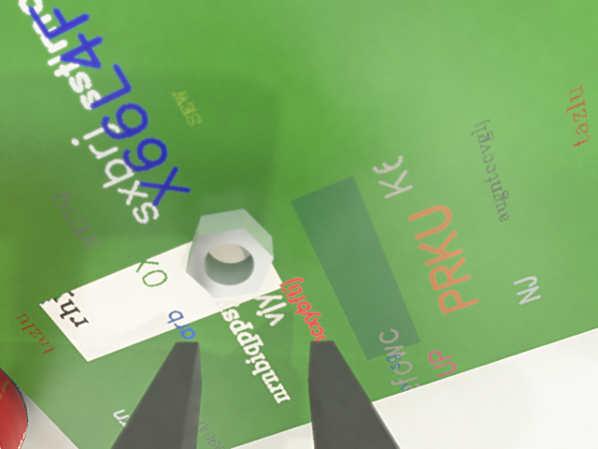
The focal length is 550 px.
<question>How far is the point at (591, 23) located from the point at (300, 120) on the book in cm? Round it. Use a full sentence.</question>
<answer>Going straight from the point at (300, 120) on the book to the point at (591, 23) covers 6 centimetres.</answer>
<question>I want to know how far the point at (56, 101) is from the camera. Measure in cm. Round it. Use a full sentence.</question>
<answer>The point at (56, 101) sits 10 centimetres from the camera.</answer>
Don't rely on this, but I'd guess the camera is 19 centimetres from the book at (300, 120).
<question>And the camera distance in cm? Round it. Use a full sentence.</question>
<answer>The z-distance from the camera to the book at (300, 120) is 11 centimetres.</answer>
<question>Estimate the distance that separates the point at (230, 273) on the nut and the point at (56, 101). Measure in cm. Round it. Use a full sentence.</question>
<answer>The vector from the point at (230, 273) on the nut to the point at (56, 101) has a length of 5 centimetres.</answer>
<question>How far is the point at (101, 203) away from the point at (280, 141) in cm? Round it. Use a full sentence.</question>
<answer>The point at (101, 203) and the point at (280, 141) are 4 centimetres apart.</answer>
